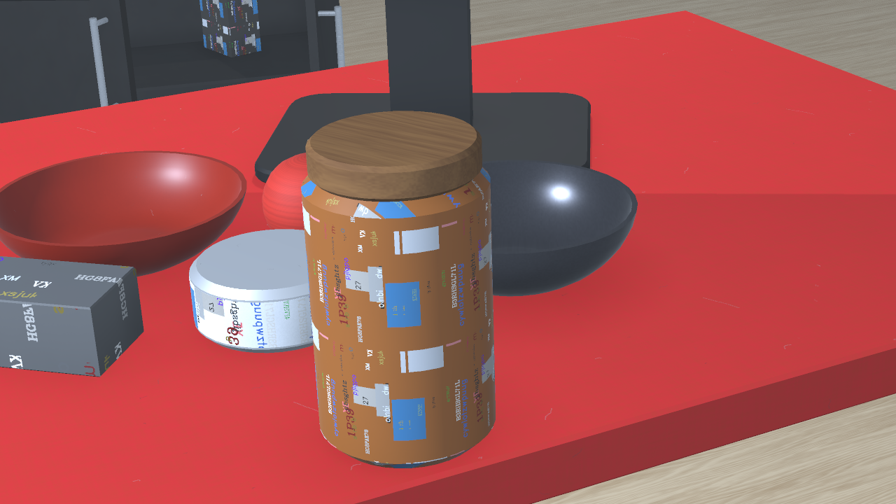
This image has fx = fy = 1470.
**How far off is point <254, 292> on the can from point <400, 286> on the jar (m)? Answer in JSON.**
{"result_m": 0.151}

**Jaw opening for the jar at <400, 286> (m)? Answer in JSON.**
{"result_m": 0.077}

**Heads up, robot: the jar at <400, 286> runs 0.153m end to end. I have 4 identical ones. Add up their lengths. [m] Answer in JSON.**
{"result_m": 0.612}

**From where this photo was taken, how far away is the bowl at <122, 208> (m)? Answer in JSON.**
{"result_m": 0.899}

